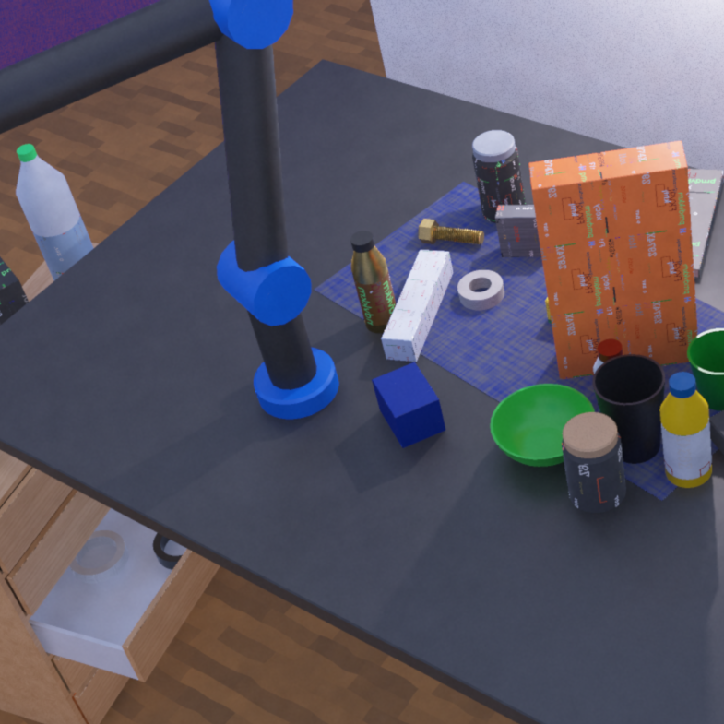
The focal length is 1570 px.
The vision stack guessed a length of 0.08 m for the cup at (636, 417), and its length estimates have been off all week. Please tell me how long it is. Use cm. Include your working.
Depth ≈ 189.2 cm
Edge pixels: (628, 354), (628, 462)
Size in the image = 462 − 354 = 108 px
Real size = depth × size in the image / focal length = 189.2 × 108 / 1570 = 13.0 cm
